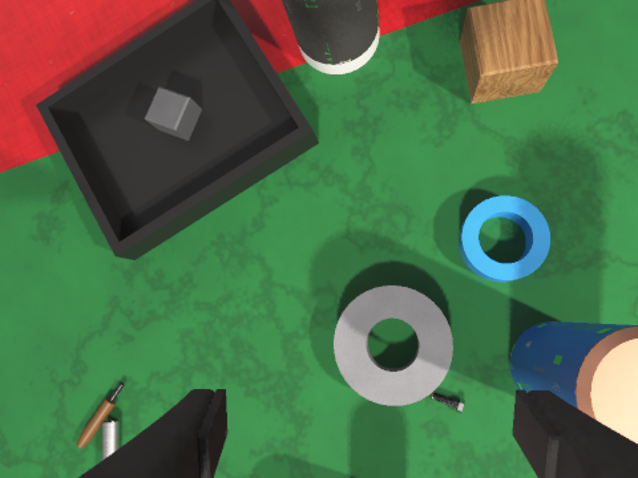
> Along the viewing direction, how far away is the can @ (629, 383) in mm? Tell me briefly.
The z-distance from the camera to the can @ (629, 383) is 198 millimeters.
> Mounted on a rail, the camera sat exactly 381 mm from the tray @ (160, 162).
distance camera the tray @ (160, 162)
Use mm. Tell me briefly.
The range from the camera to the tray @ (160, 162) is 381 millimeters.
